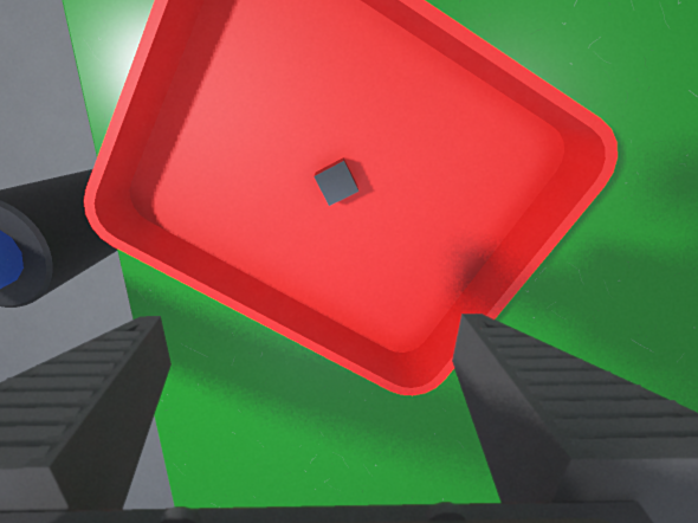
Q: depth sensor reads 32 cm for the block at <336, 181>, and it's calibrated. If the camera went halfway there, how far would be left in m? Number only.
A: 0.16
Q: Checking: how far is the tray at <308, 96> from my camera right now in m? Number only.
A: 0.323
